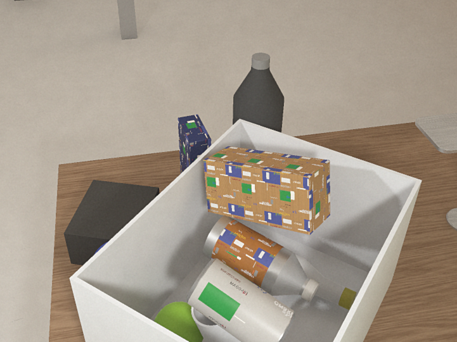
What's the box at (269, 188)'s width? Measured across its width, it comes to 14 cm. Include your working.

Actual size = 14.0 cm, as given
No estimate is needed, so the answer is 14.0 cm.
